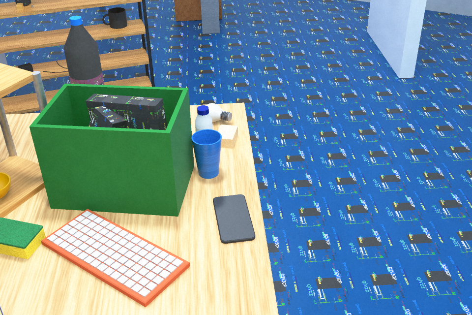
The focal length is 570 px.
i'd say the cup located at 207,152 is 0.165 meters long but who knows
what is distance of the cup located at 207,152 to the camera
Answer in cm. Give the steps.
True size: about 12.0 cm
Edge pixels: (206, 129), (206, 178)
Size in pixels = 178 - 129 = 49 px
Distance = focal length * true size / size in pixels = 570 * 12.0 / 49 = 139.6 cm
